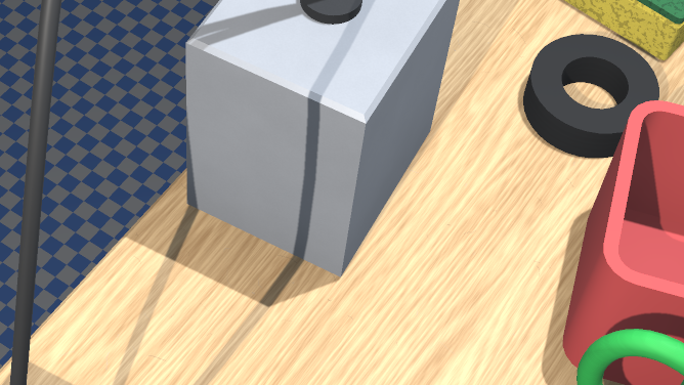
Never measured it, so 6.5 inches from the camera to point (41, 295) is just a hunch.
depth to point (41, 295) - 60.4 inches
